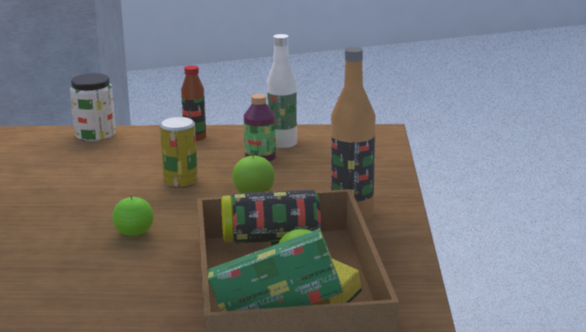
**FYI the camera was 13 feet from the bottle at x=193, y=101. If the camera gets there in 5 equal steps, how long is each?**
2.6 feet

